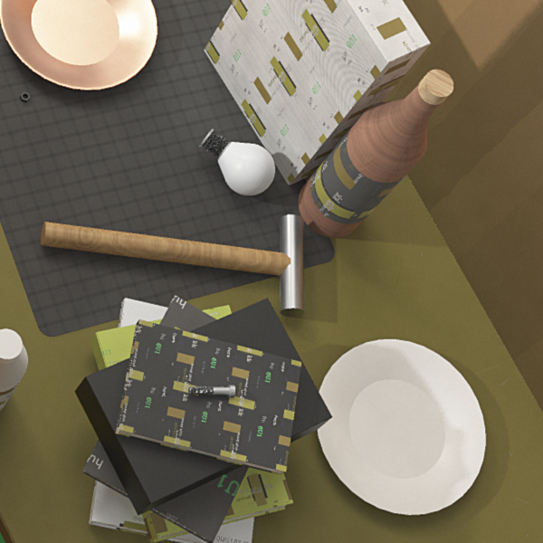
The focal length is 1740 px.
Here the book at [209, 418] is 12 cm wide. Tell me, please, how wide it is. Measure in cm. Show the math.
Actual span ≈ 12.0 cm (your figure)
There's nothing to calculate: the width is 12.0 cm.
